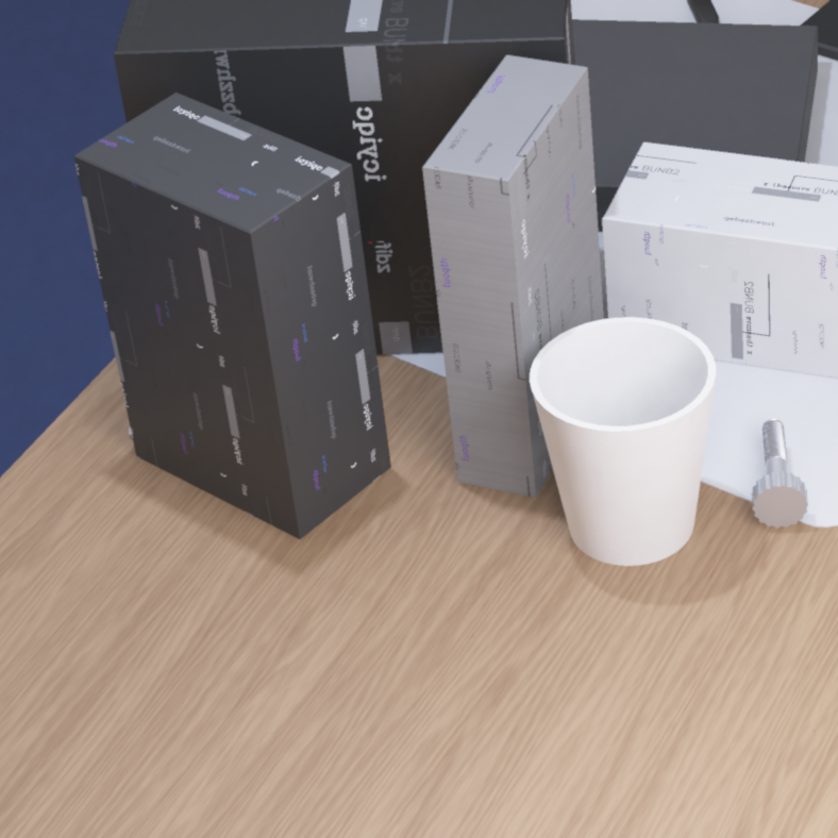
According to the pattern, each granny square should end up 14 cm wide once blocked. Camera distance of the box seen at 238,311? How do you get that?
Real span: about 18.9 cm
Edges: (200, 102), (290, 534)
Apparent span = sqrt((290 - 200)^2 + (534 - 102)^2) = 441 px
Focal length: about 2670 px
Distance from the camera = focal length * real span / apparent span = 2670 * 18.9 / 441 = 114.4 cm
